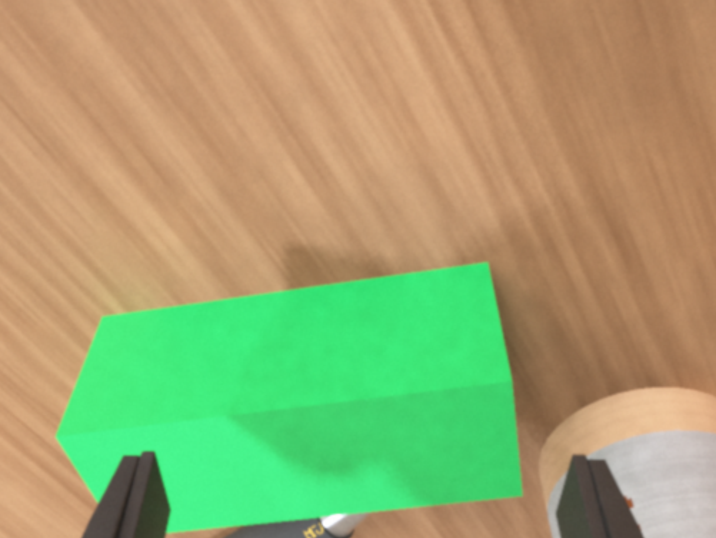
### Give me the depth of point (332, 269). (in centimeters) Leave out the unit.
19

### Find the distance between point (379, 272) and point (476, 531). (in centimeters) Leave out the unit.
11.3

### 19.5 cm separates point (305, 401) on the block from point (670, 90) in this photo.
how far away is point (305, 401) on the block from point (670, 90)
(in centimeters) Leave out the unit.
19.5

